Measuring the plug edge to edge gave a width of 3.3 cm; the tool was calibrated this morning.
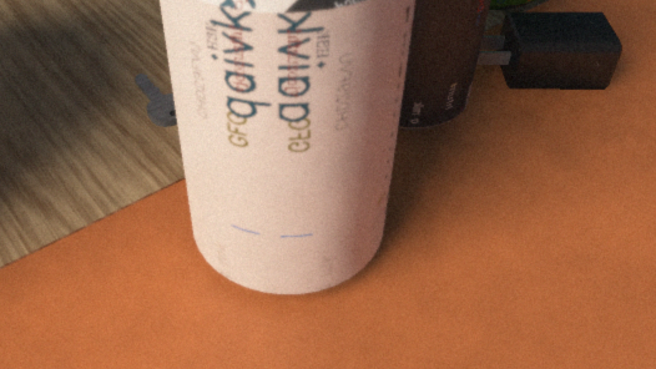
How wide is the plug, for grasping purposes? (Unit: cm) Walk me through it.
Real size ~ 3.3 cm (as stated)
So the width is 3.3 cm.
